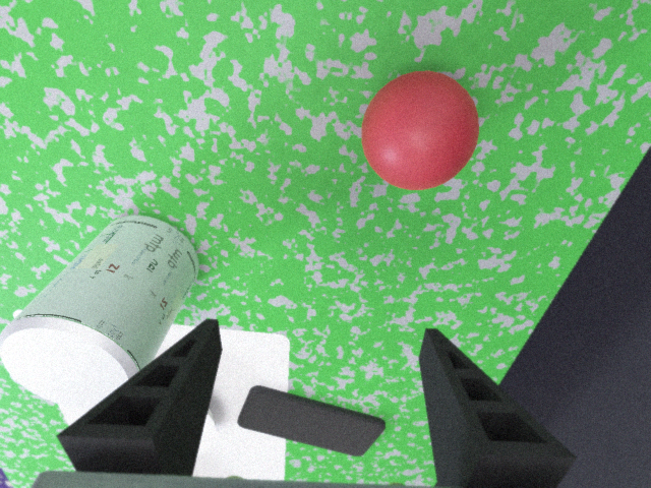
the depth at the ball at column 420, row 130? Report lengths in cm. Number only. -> 17.8
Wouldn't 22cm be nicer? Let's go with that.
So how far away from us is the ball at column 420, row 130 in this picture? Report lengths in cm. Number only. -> 17.8
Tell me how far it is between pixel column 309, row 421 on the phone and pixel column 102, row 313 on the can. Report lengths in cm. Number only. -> 26.3
